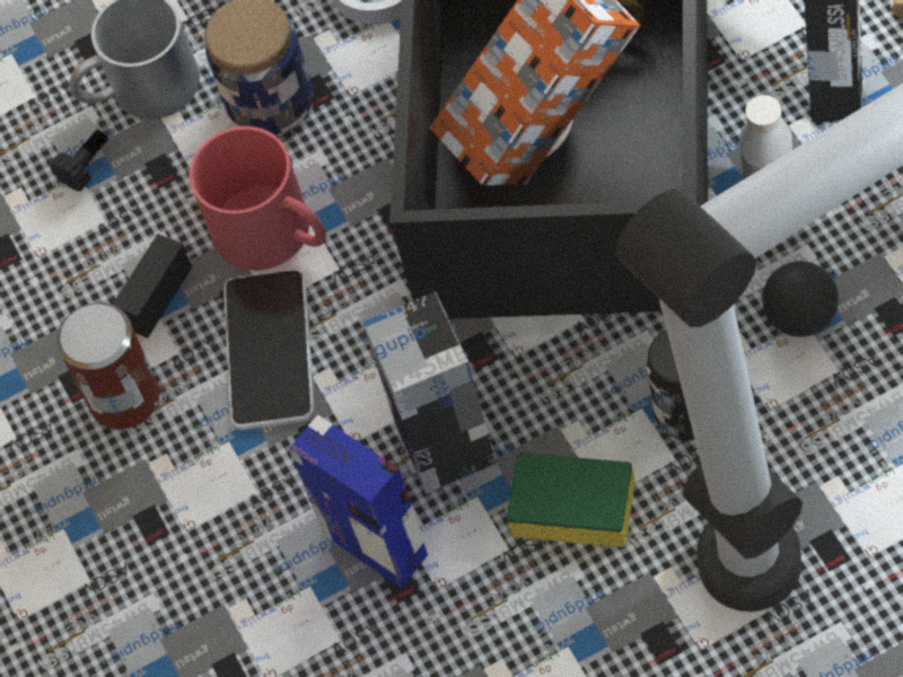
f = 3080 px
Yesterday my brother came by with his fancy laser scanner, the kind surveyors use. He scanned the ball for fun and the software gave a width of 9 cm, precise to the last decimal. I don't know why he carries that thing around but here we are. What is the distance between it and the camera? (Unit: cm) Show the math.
Physical size ≈ 9.0 cm (given)
Edges: (762, 299), (838, 299)
Size in pixels = 838 − 762 = 76 px
Depth = focal length × physical size ÷ size in pixels = 3080 × 9.0 ÷ 76 = 364.7 cm
